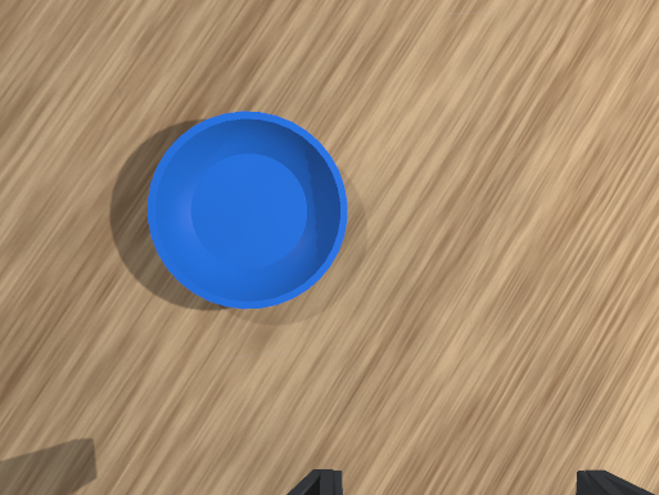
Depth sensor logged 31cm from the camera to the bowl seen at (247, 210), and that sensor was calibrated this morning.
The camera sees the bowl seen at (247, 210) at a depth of 31cm.
